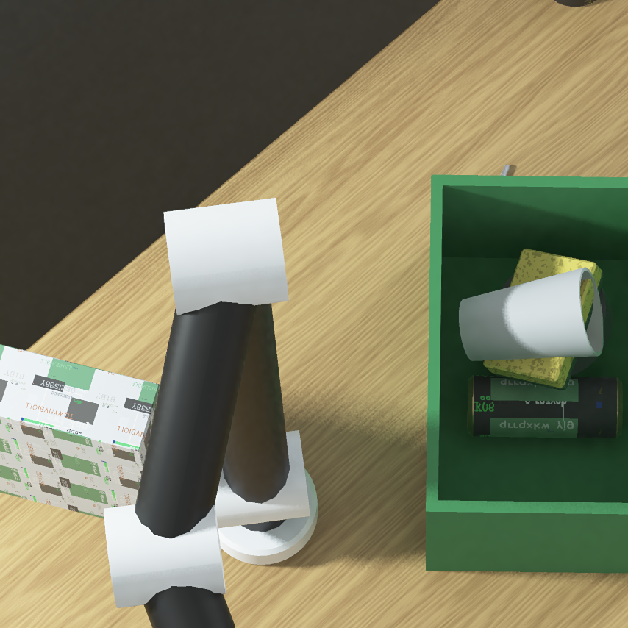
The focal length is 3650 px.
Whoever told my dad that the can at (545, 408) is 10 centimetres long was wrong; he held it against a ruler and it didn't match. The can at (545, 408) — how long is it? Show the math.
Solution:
Distance from the camera: about 315.6 cm
Edges: (467, 405), (622, 407)
Apparent size = sqrt((622 - 467)^2 + (407 - 405)^2) = 155 px
Physical size = distance from the camera * apparent size / focal length = 315.6 * 155 / 3650 = 13.4 cm
